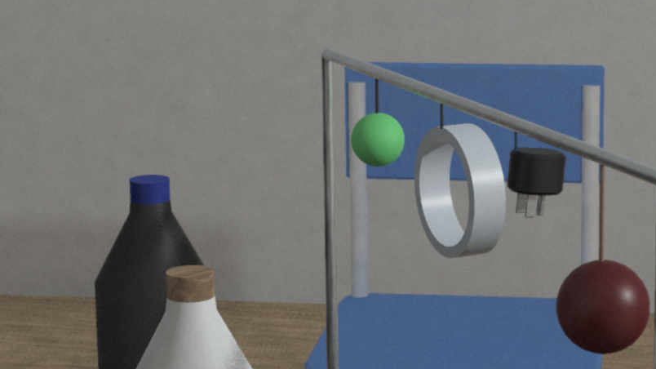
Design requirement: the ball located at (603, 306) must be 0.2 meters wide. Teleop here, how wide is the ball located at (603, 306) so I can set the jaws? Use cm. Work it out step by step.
Distance ≈ 121.5 cm
Endpoints: (556, 306), (649, 306)
Size in the image = 649 − 556 = 93 px
Focal length ≈ 2030 px
True size = distance × size in the image ÷ focal length = 121.5 × 93 ÷ 2030 = 5.6 cm
